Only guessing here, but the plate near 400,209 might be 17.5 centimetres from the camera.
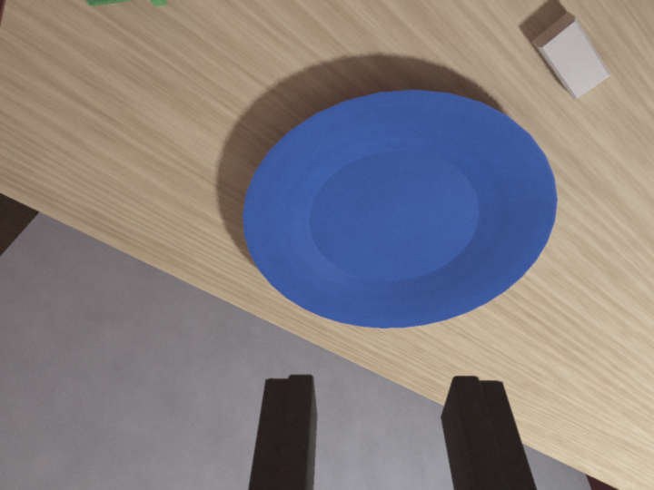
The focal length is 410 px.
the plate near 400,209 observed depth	31.5 centimetres.
